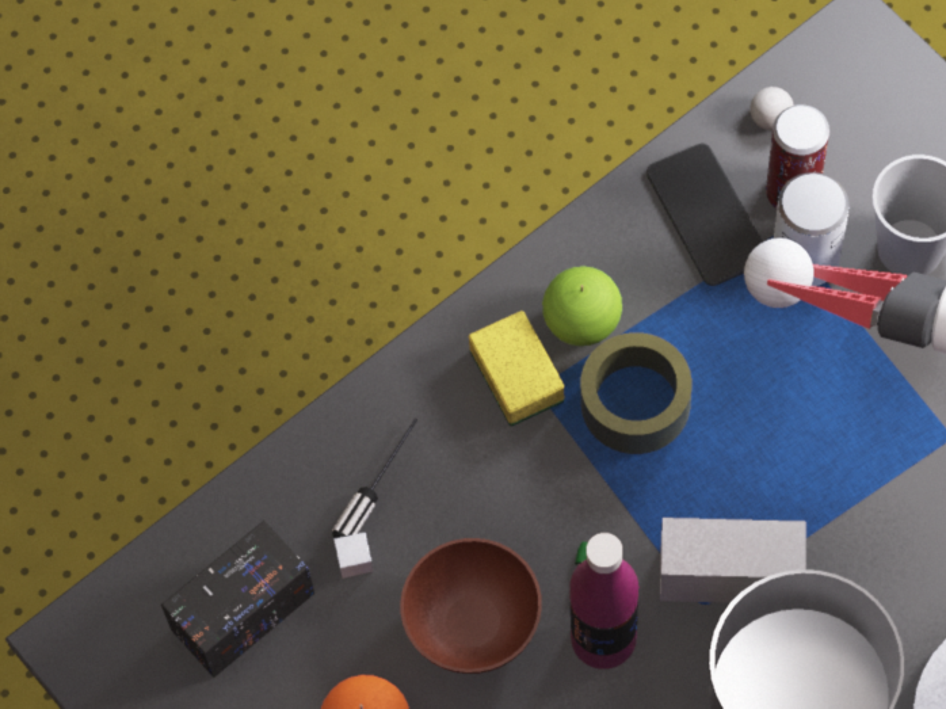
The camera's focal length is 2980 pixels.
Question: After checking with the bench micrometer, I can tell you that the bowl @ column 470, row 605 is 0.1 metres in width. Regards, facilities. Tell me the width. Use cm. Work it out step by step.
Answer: Physical size = 10.0 cm, as given
There's nothing to calculate: the width is 10.0 cm.
